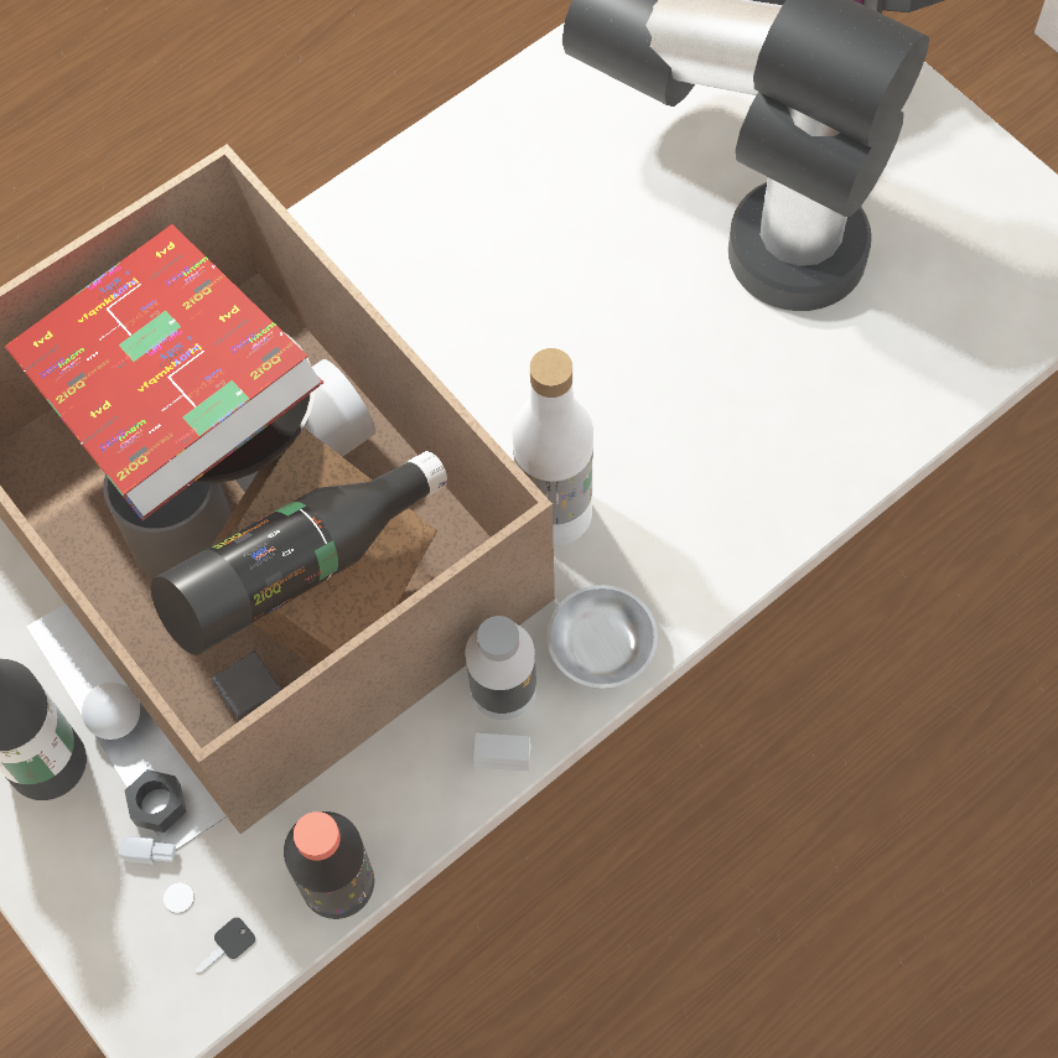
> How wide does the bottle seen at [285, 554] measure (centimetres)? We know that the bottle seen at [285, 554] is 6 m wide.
It looks closer to 6 centimetres, so I'd double-check that 6 m.
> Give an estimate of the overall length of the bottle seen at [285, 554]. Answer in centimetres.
Maybe 24 centimetres.
